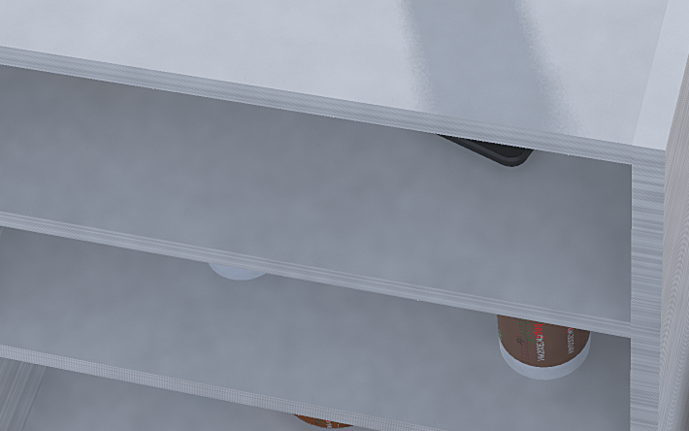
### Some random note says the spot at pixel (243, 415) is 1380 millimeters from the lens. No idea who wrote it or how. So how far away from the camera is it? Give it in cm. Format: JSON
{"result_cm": 161.2}

